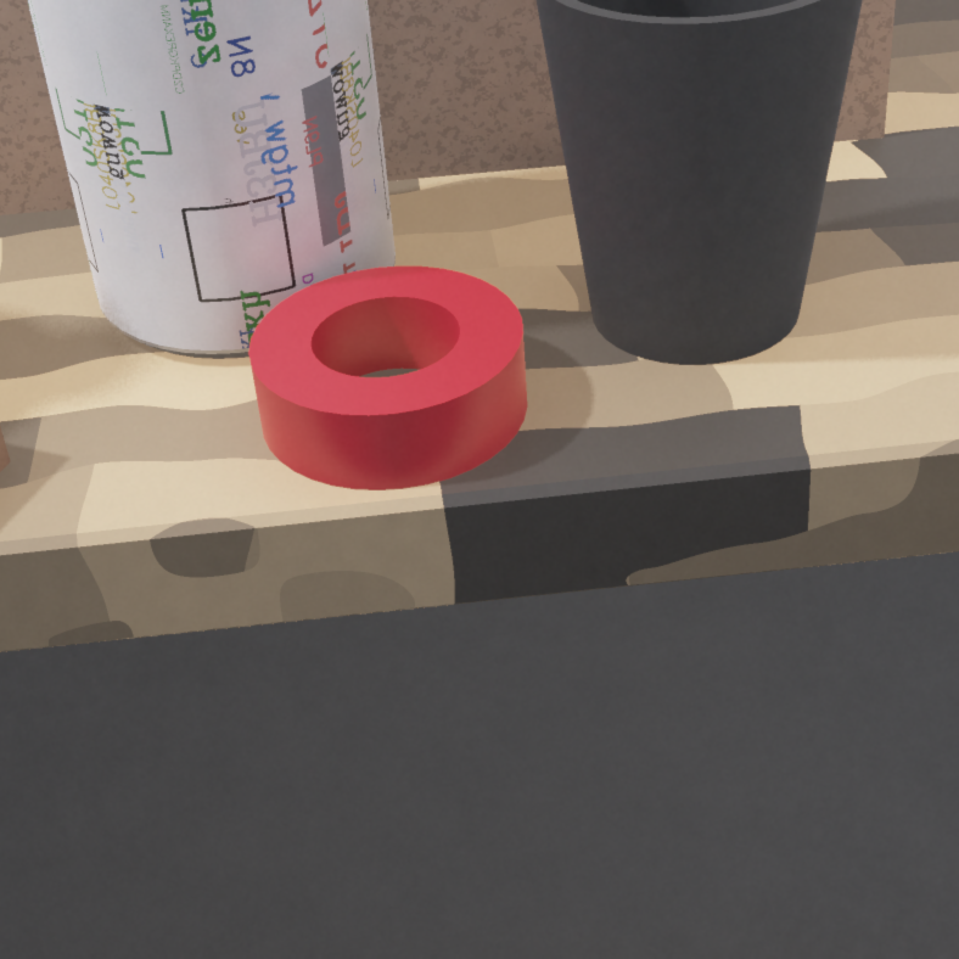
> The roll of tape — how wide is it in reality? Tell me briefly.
Width-wise, the roll of tape comes in at 5.6 centimeters.
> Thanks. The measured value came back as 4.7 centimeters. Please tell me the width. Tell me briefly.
In reality, the roll of tape is 4.7 centimeters wide.
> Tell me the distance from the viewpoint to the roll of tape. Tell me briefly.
The roll of tape has a depth from the camera of 28.5 centimeters.
